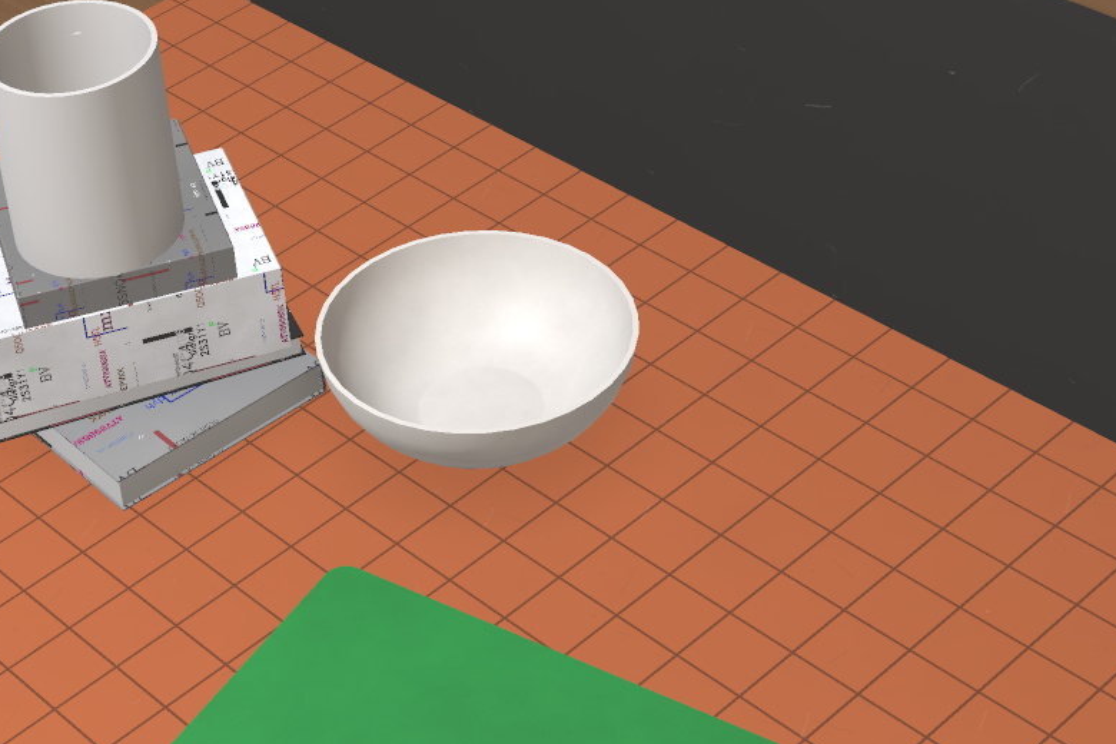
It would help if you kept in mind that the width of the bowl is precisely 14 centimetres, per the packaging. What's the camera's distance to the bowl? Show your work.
Actual size = 14.0 cm (as stated)
Endpoints: (316, 349), (634, 349)
Size in pixels = 634 − 316 = 318 px
Focal length ≈ 2490 px
Depth = focal length × actual size ÷ size in pixels = 2490 × 14.0 ÷ 318 = 109.6 cm
